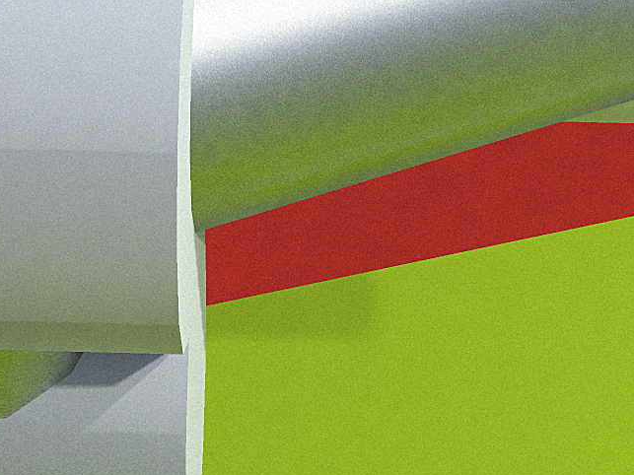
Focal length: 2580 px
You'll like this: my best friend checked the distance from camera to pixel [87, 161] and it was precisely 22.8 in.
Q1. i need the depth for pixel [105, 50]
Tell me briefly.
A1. Pixel [105, 50] has a depth from the camera of 22.9 in.

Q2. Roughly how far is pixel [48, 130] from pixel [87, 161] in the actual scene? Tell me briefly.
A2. Between pixel [48, 130] and pixel [87, 161], the distance is 0.4 in.

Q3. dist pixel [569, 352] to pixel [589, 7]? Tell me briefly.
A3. A string stretched from pixel [569, 352] to pixel [589, 7] would measure 15.7 in.

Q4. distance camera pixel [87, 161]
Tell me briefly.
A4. In camera coordinates, pixel [87, 161] has a depth of 22.8 in.

